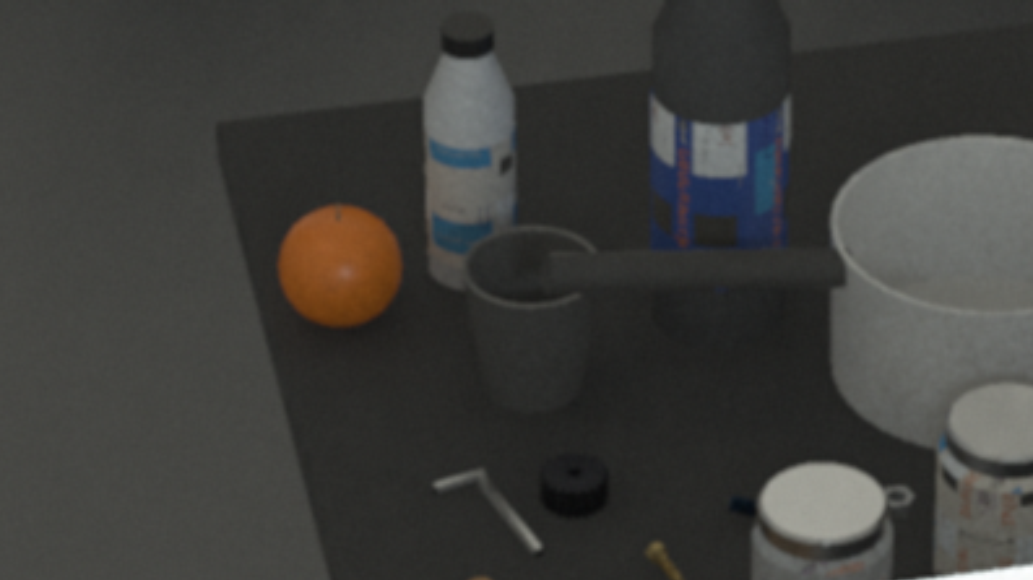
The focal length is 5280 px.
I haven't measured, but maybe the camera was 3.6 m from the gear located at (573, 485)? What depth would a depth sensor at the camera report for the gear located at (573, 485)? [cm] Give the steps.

True size ≈ 3.5 cm
Edge pixels: (542, 486), (607, 486)
Size in pixels = 607 − 542 = 65 px
Distance from the camera = focal length × true size ÷ size in pixels = 5280 × 3.5 ÷ 65 = 284.3 cm
